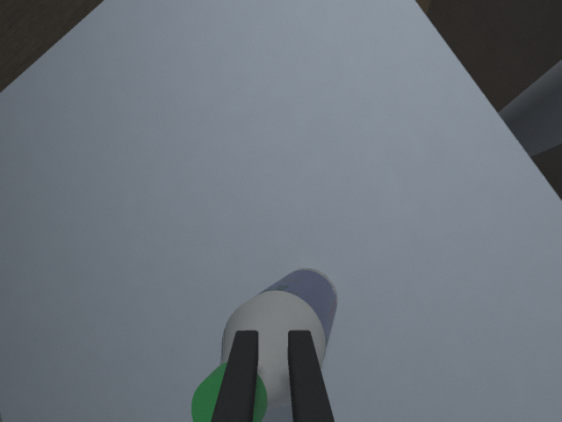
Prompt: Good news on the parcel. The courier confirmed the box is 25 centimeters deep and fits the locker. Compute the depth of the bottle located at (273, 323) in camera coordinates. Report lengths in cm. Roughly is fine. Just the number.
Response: 15

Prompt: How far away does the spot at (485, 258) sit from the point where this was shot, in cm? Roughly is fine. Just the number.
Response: 26

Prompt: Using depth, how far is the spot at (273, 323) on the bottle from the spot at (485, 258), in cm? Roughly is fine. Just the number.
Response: 23

